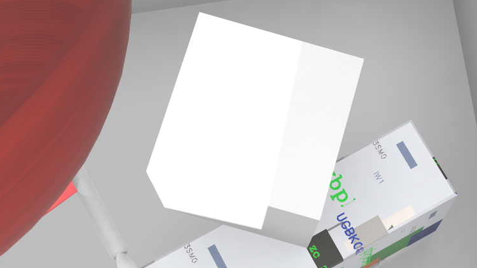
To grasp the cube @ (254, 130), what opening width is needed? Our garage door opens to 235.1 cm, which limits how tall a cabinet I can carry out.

4.2 cm

